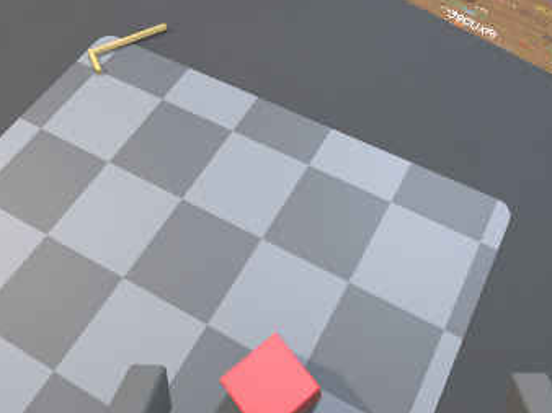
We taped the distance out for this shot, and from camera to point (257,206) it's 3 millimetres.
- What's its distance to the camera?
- 3 millimetres can't be right. It looks like about 303 millimetres.
